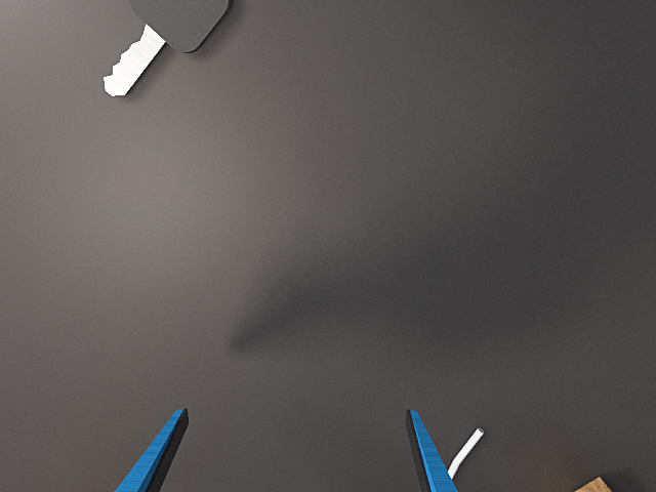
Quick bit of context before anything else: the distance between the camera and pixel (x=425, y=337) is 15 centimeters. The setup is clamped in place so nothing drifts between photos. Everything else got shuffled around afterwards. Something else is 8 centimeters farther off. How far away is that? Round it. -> 23 centimeters
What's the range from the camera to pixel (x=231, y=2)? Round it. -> 12 centimeters
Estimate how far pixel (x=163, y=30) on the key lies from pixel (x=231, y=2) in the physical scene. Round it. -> 2 centimeters
